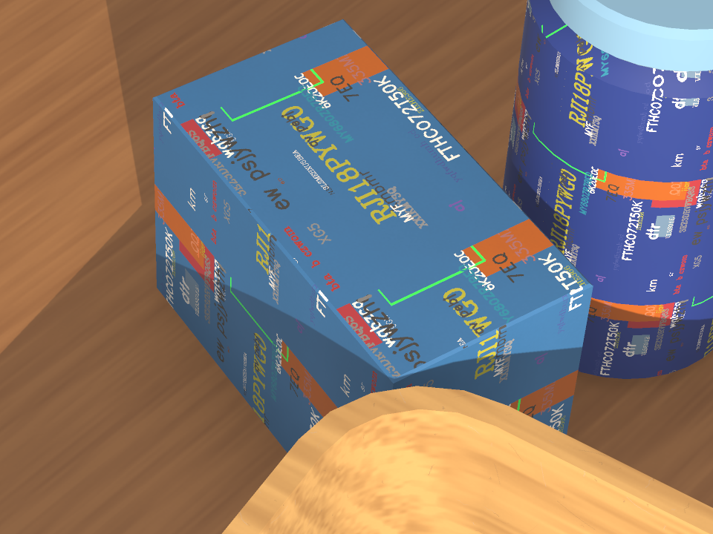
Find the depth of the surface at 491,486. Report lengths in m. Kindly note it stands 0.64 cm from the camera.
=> I think there's been a mix-up: it looks like 0.641 meters, not 0.64 cm.
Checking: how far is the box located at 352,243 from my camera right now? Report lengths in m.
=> 0.666 meters.
